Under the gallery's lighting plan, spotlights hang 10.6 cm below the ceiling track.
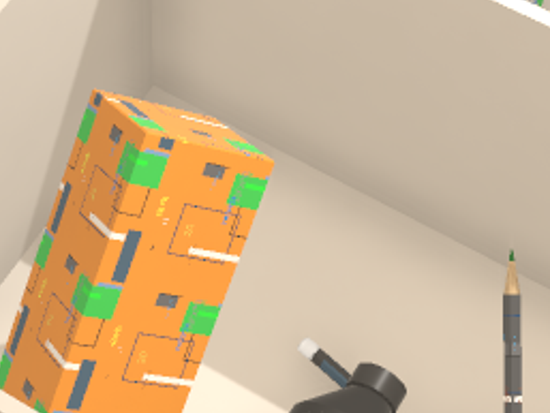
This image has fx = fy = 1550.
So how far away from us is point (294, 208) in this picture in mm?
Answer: 924
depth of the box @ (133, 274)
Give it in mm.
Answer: 725
